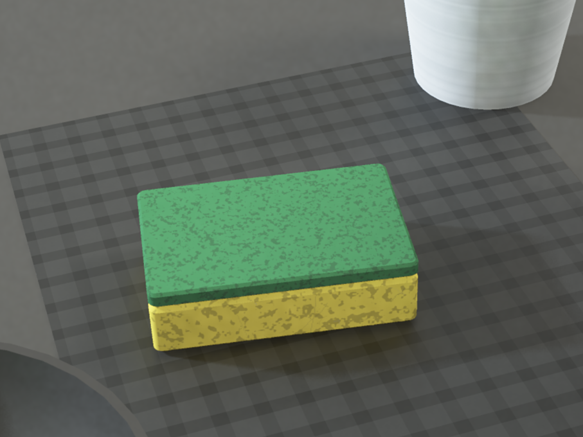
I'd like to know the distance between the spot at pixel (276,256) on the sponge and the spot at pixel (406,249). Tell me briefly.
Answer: approx 4.5 cm
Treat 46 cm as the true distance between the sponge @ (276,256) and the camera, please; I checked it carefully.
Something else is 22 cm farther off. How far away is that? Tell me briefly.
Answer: It works out to 68 cm.
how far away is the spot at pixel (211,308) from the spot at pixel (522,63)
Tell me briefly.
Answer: Straight line: 18.8 cm.
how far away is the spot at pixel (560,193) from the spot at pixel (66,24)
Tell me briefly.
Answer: It comes to 25.7 cm.
